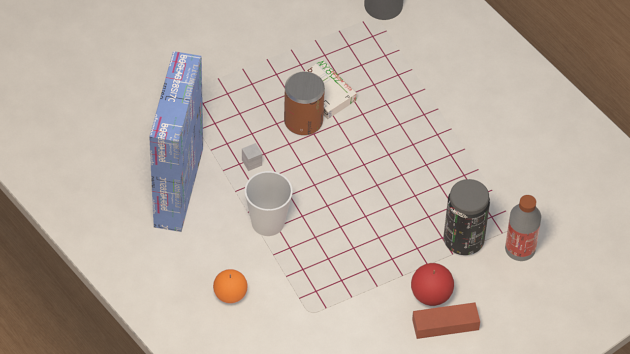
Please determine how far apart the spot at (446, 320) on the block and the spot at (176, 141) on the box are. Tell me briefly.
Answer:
It's about 1.9 feet.
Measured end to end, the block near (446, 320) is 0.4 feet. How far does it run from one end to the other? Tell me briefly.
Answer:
That's given as 0.4 feet.
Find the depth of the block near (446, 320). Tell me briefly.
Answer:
That's 15.7 feet.
